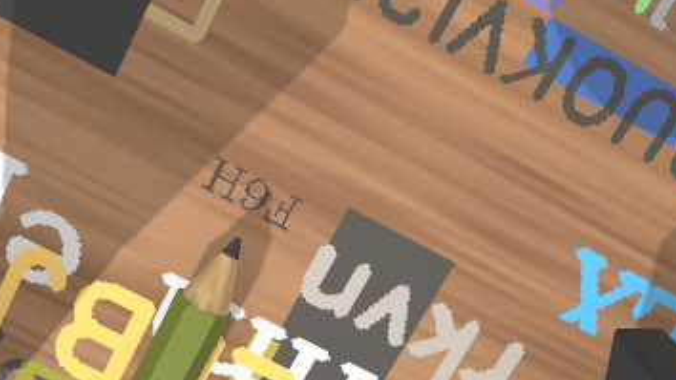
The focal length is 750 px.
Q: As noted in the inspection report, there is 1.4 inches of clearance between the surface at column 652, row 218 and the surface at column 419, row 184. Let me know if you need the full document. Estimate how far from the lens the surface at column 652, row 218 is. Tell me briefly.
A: 4.6 inches.
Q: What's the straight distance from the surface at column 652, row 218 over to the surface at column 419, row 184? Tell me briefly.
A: According to the information above, 1.4 inches.
